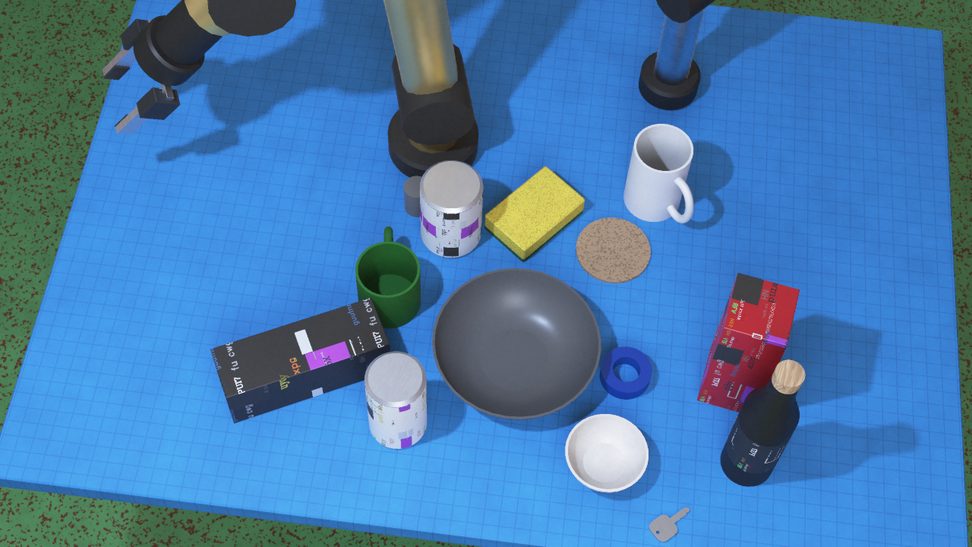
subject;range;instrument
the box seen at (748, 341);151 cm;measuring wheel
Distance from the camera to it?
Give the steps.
Depth = 151.0 cm (your figure)
Answer: 151.0 cm
